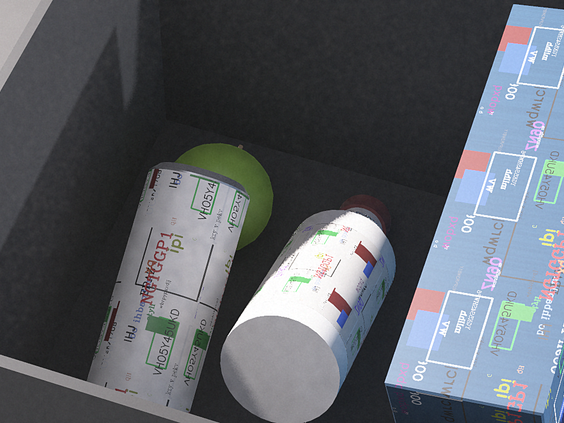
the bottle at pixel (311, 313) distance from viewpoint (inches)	31
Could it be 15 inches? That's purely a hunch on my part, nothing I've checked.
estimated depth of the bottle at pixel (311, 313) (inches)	31
